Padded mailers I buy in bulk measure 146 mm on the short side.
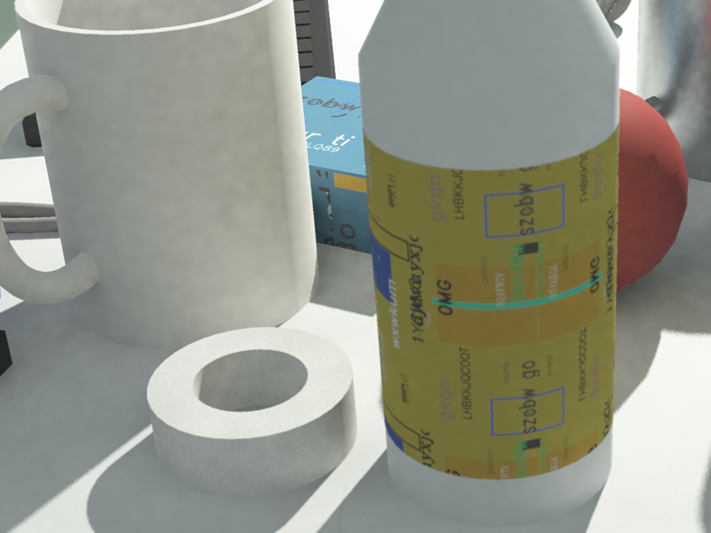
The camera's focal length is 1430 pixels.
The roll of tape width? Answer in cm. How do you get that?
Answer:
Distance ≈ 38.8 cm
Endpoints: (152, 427), (354, 397)
Size in pixels = sqrt((354 - 152)^2 + (427 - 397)^2) = 204 px
Physical size = distance * size in pixels / focal length = 38.8 * 204 / 1430 = 5.5 cm
